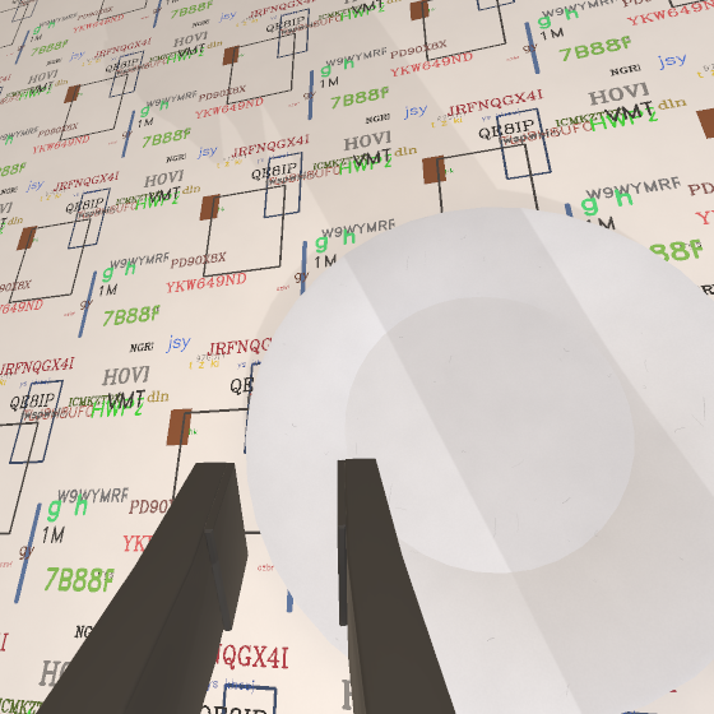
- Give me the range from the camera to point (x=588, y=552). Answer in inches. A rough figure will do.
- That's 7 inches.
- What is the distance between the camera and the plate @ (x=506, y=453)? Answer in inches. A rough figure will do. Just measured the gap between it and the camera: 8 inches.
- I'll go with the given 8 inches.
